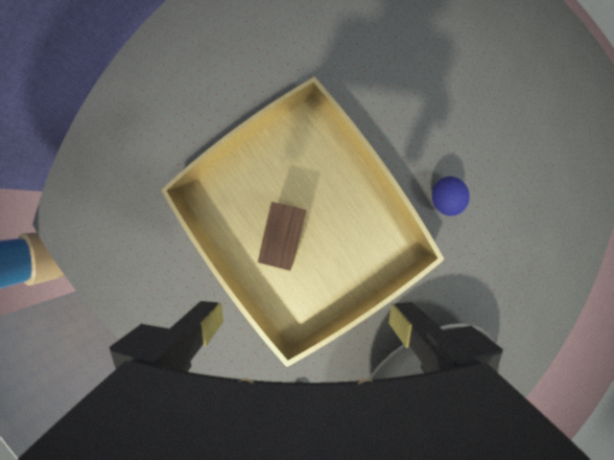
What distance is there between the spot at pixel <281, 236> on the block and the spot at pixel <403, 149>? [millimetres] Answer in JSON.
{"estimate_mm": 154}
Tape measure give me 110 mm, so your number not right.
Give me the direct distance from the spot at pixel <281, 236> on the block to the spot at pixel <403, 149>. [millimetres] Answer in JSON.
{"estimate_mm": 110}
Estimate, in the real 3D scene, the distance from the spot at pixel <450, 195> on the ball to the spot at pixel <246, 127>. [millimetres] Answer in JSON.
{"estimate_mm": 141}
